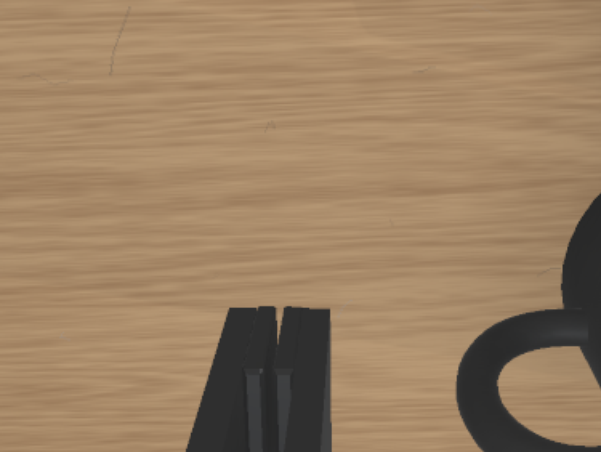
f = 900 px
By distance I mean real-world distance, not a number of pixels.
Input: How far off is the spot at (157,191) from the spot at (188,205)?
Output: 0.9 centimeters.
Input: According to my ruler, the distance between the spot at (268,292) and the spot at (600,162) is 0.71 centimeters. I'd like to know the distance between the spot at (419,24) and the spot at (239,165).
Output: 6.2 centimeters.
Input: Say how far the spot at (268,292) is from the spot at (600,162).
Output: About 10 centimeters, going by the photo. Is 0.71 centimeters a typo?
